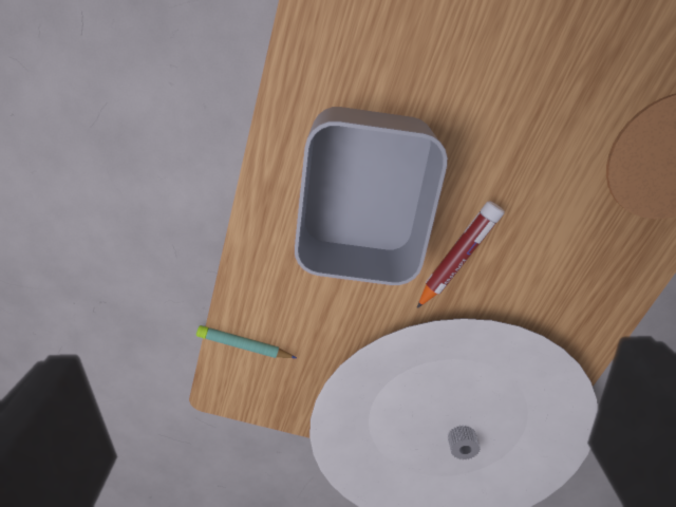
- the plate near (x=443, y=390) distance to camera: 0.45 metres
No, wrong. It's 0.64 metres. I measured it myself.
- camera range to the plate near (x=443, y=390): 0.64 metres
